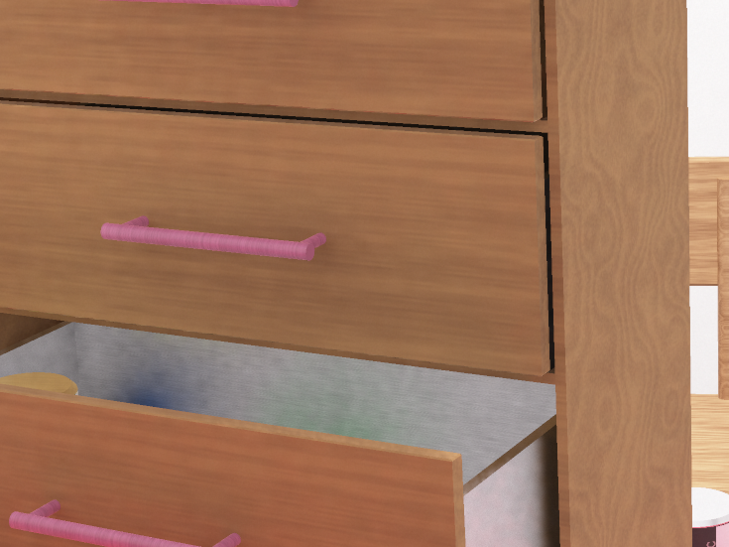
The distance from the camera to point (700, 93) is 14 feet.
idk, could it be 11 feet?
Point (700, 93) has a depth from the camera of 14 feet.
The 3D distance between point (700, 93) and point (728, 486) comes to 5 feet.
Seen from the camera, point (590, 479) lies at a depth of 4 feet.
